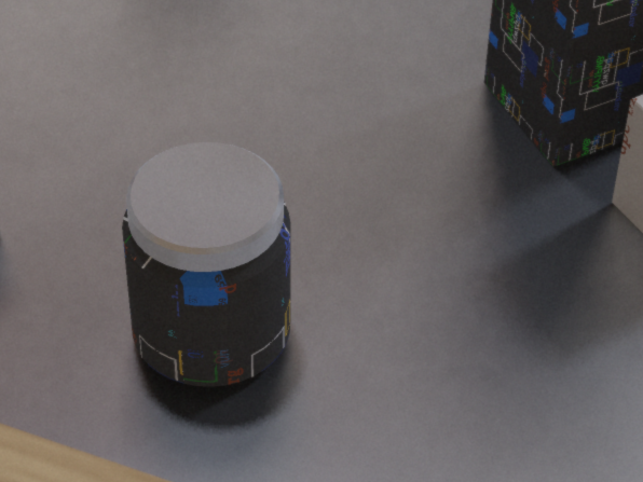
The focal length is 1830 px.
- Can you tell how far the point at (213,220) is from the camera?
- 79 centimetres
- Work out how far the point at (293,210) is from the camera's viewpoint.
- 92.6 centimetres
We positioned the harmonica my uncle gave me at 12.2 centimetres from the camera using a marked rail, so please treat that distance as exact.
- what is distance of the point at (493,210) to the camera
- 92.7 centimetres
